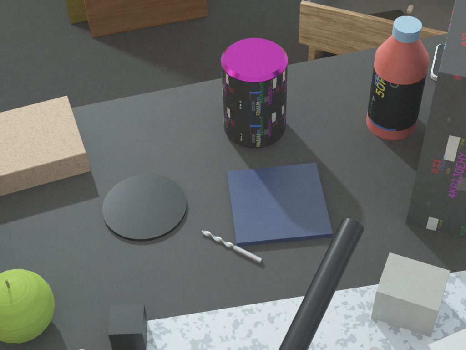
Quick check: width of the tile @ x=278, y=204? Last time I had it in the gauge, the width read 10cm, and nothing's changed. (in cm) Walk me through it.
Physical size ≈ 10.0 cm (your figure)
No estimate is needed, so the answer is 10.0 cm.
